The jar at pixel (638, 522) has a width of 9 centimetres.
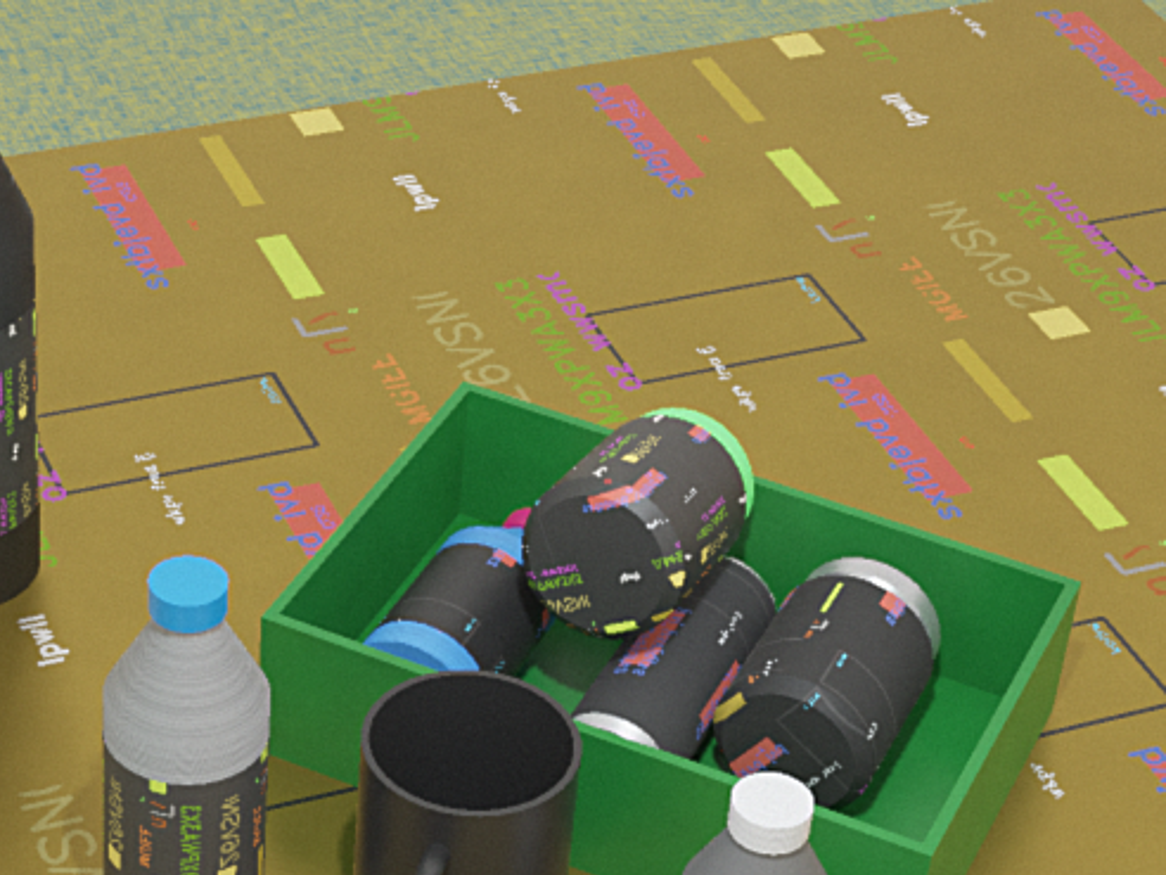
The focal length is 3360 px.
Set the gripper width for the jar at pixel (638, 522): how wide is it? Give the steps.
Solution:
True span ≈ 9.0 cm (from the question)
So the width is 9.0 cm.
